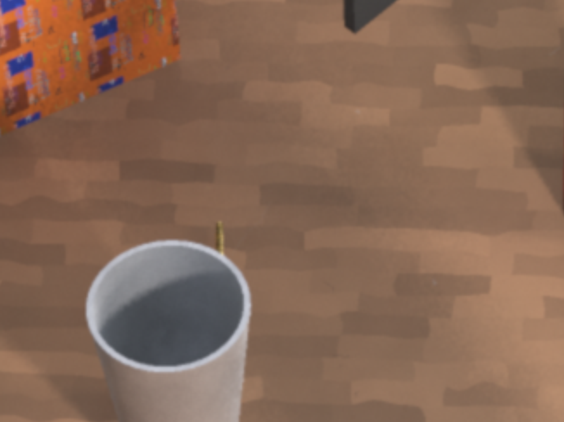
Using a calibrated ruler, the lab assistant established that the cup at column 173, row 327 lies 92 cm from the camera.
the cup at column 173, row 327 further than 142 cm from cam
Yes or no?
No.
